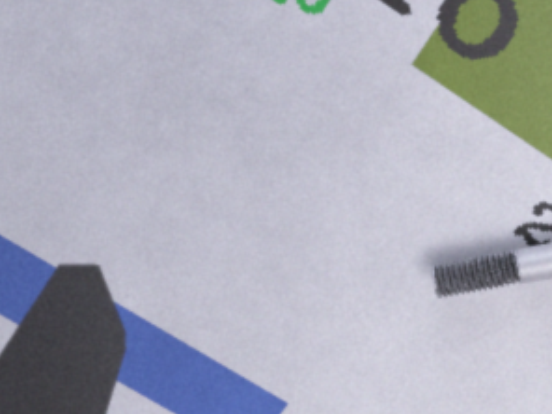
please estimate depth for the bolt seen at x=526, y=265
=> 21.7 centimetres
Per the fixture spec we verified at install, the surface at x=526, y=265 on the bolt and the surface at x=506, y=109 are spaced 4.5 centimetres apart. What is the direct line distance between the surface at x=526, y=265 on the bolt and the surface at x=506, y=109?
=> 4.5 centimetres
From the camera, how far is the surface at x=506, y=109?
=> 22.9 centimetres
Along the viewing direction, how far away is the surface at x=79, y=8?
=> 24.9 centimetres
